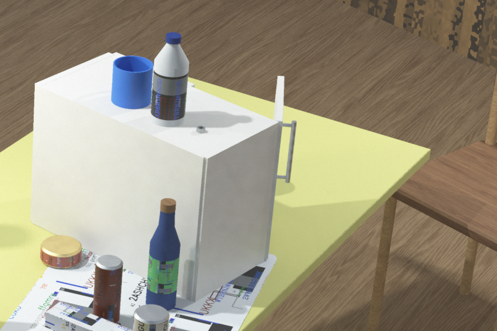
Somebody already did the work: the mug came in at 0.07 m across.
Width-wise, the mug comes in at 0.07 m.
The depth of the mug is 3.17 m.
